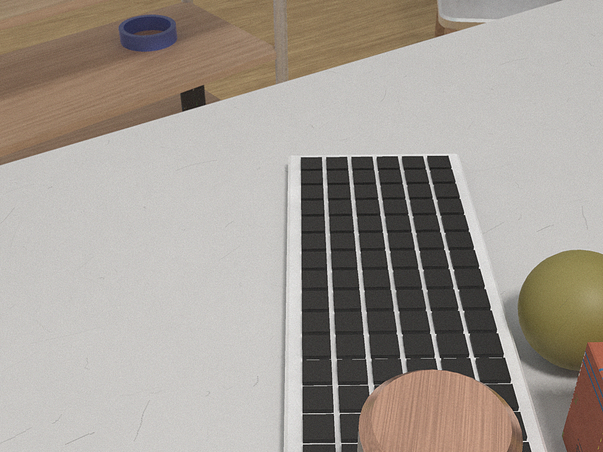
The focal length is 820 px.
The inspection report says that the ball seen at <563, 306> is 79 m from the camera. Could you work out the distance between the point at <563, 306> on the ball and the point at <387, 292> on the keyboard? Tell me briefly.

It comes to 0.11 m.

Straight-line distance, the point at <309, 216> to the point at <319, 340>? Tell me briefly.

approx 0.12 m

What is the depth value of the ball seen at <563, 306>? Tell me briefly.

That 79 m doesn't fit this picture. I'd estimate 0.43 m.

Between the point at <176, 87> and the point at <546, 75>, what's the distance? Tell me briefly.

Close to 0.61 m.

